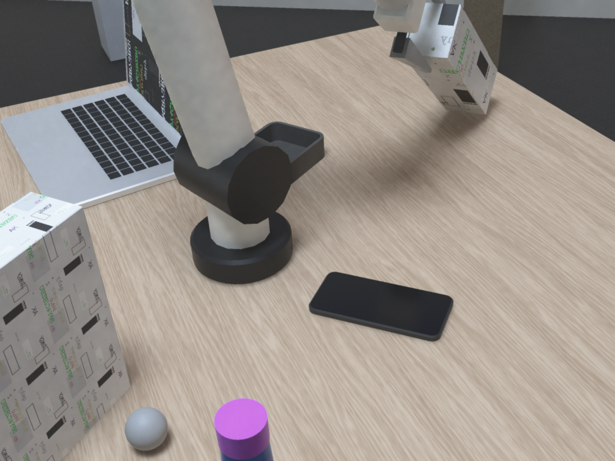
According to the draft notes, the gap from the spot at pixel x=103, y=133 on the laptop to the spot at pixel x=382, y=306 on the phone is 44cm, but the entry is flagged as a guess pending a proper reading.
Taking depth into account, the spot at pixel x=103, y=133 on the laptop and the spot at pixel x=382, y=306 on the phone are 58.6cm apart.
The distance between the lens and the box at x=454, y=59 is 102.2cm.
